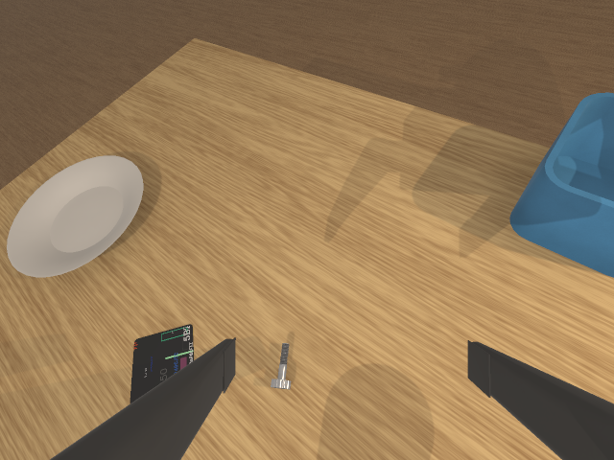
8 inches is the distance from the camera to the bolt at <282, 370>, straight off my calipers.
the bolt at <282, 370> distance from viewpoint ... 8 inches
